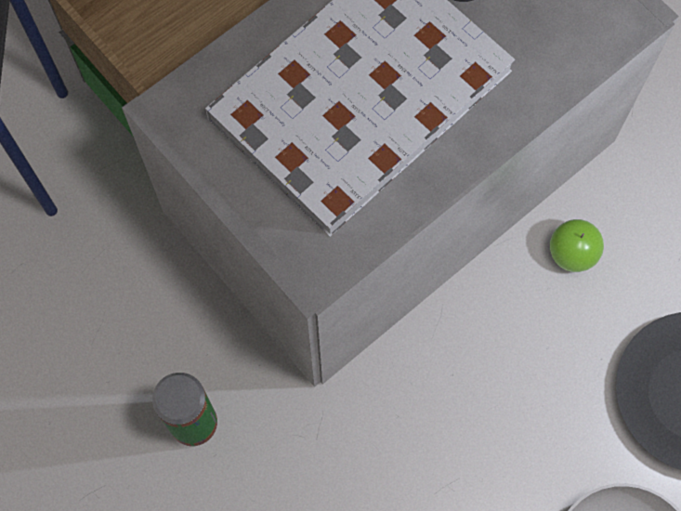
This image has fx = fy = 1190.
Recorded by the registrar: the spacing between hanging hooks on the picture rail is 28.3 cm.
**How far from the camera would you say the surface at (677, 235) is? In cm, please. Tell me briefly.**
138.4 cm.

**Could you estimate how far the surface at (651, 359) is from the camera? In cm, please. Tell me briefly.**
132.8 cm, roughly.

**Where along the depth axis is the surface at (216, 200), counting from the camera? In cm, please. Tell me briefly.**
About 110.5 cm.

